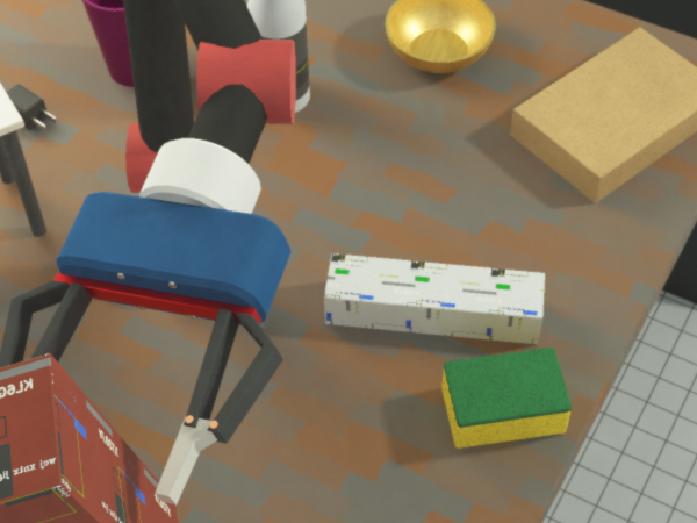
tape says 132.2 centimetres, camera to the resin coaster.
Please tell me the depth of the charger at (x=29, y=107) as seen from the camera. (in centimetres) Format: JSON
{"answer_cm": 124.6}
